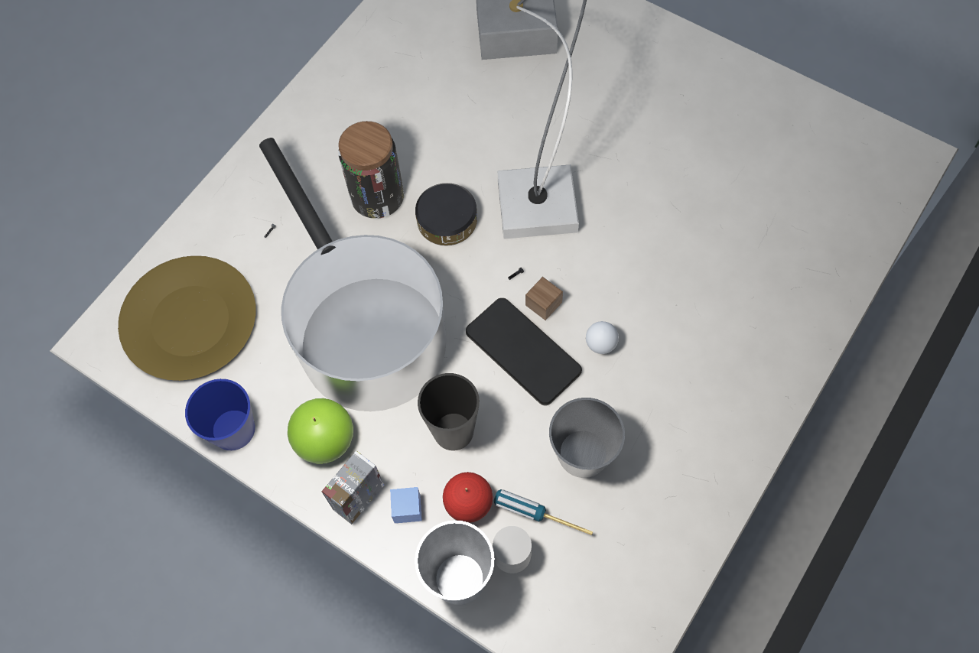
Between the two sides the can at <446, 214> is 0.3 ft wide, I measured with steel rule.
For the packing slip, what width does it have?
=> 0.3 ft.
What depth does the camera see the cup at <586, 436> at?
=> Around 4.7 ft.
